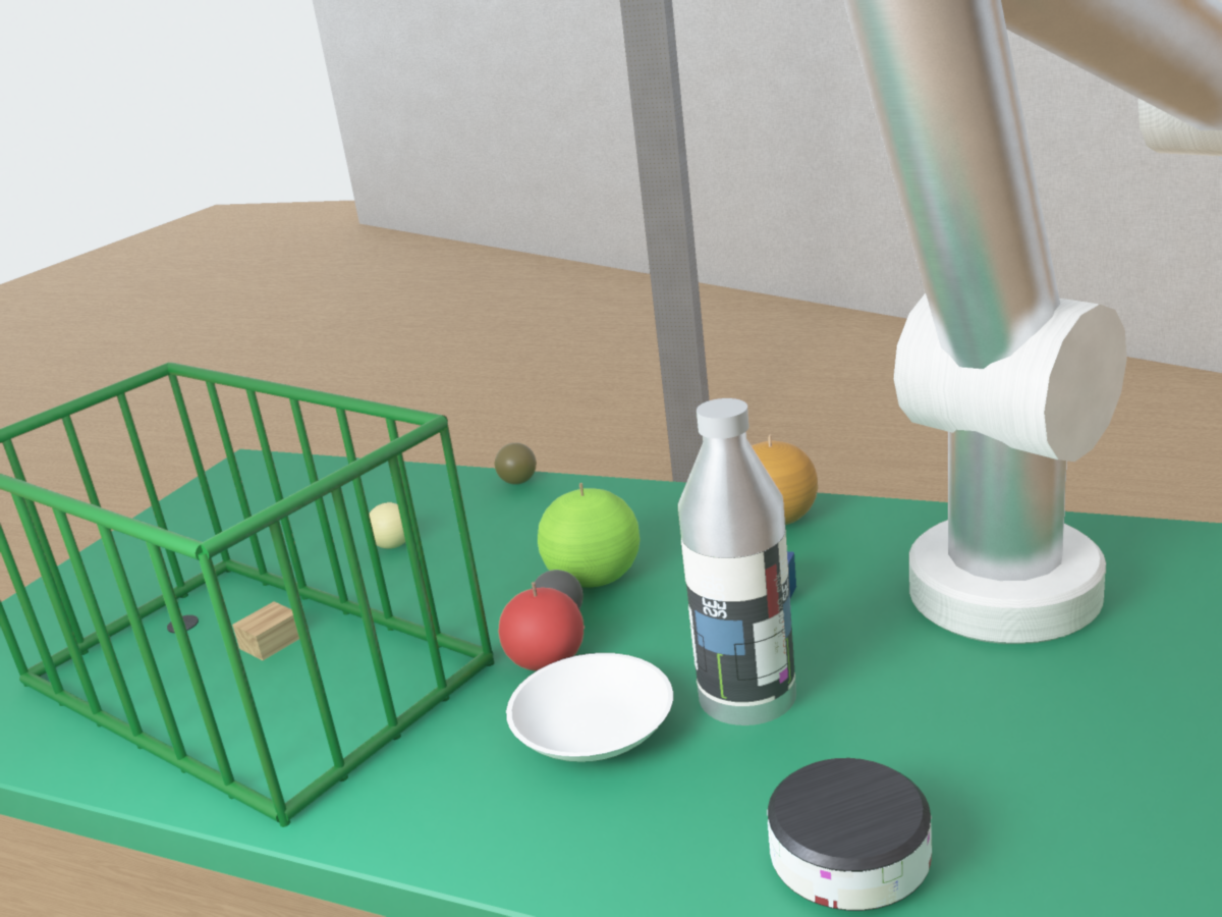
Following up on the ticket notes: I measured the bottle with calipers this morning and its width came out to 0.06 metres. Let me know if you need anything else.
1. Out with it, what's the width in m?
0.06 meters
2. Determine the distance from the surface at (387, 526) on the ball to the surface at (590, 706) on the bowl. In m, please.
0.296 meters
